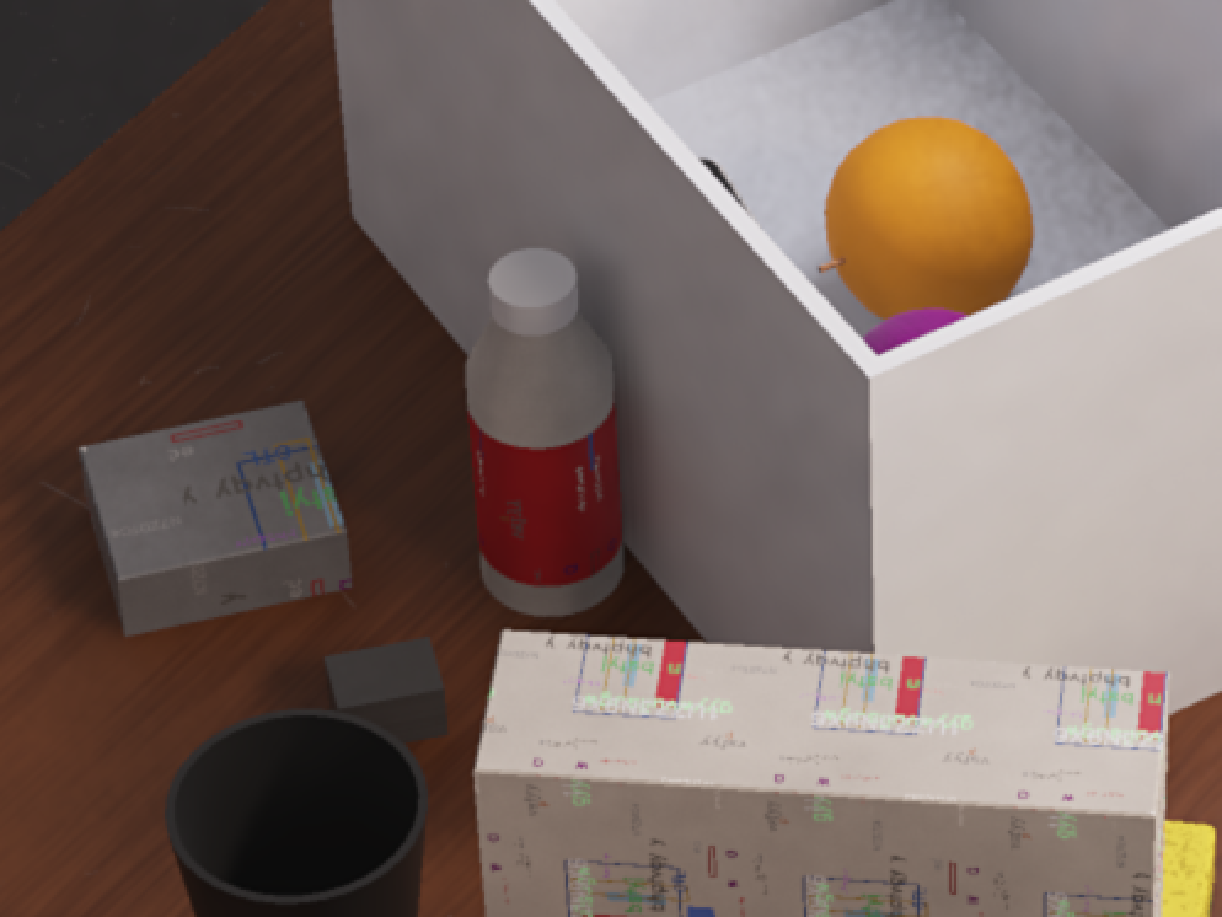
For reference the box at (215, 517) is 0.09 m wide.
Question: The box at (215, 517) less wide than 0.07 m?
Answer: No

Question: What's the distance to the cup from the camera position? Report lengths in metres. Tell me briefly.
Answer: 2.18 m.

